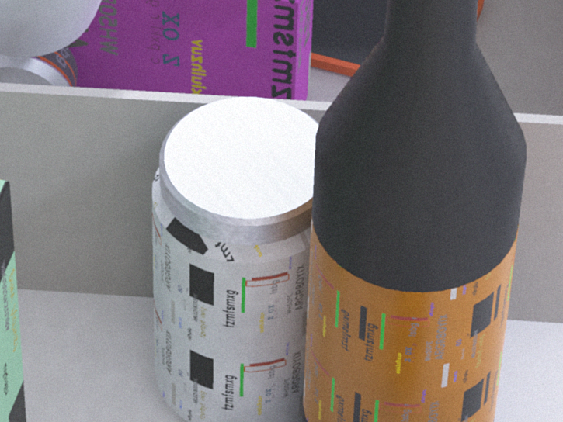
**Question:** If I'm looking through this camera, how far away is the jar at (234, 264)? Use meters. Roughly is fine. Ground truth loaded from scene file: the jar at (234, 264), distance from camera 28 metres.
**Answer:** That 28 metres doesn't fit this picture. I'd estimate 1.1 metres.

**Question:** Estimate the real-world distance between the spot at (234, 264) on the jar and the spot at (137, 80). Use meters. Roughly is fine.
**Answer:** 0.2 metres.

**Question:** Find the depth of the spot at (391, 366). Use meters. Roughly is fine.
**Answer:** 1.08 metres.

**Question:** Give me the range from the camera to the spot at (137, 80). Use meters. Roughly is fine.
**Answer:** 1.28 metres.

